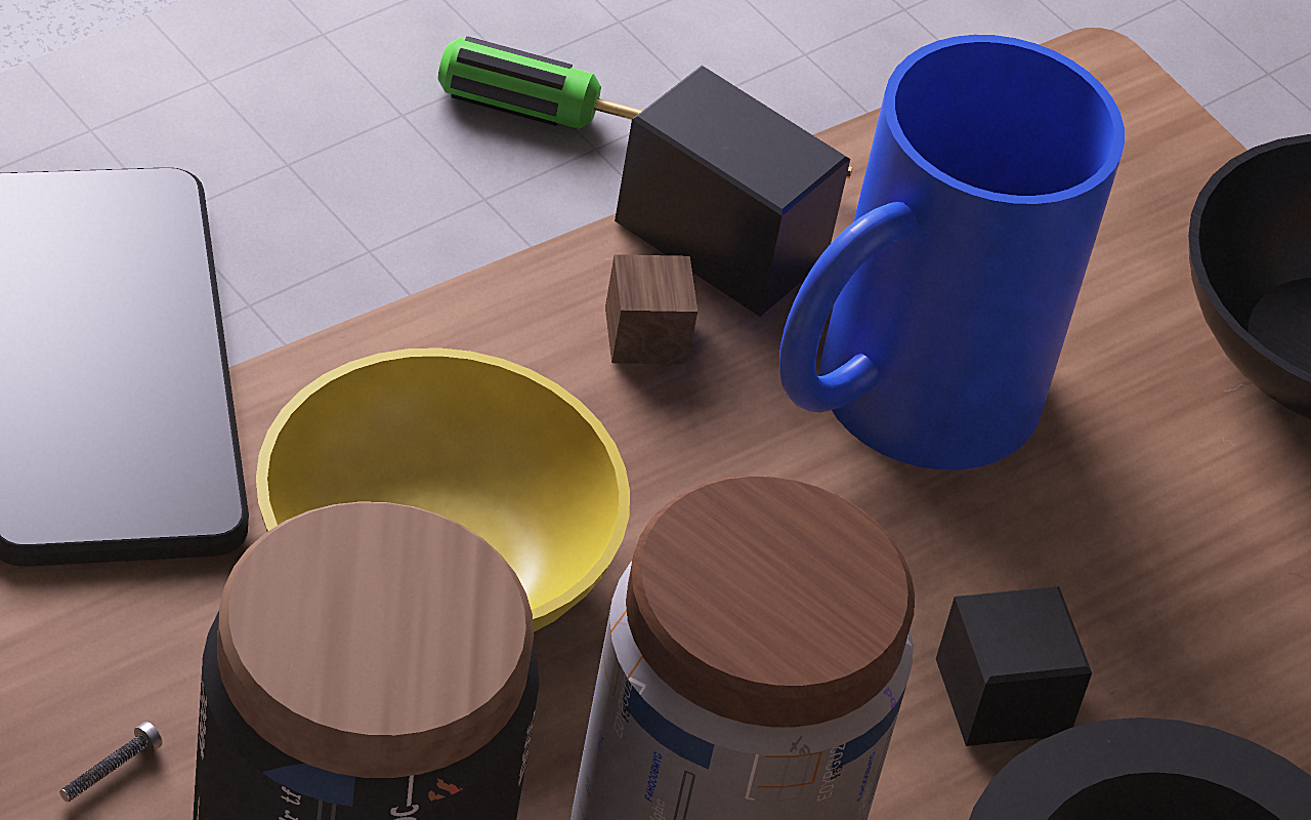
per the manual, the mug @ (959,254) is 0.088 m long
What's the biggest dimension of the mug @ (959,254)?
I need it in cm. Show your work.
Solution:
True span = 8.8 cm (given)
There's nothing to calculate: the length is 8.8 cm.
